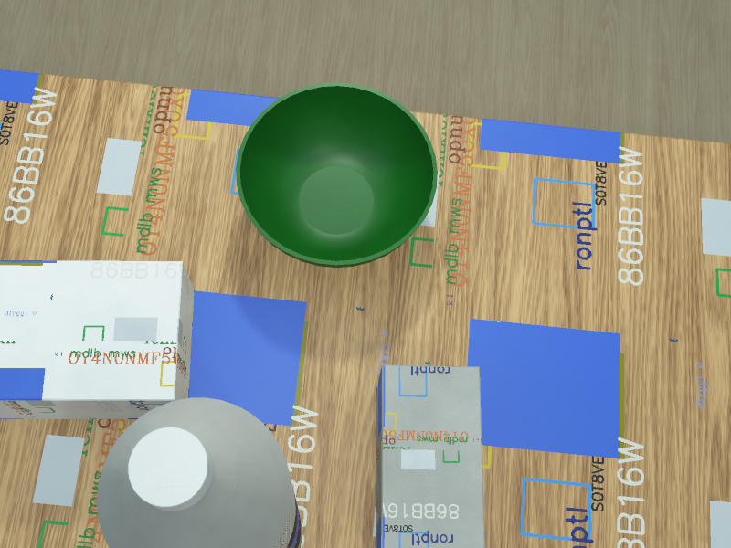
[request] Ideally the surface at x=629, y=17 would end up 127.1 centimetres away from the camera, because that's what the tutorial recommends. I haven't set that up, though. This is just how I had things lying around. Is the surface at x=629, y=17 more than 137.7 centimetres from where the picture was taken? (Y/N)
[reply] Y.
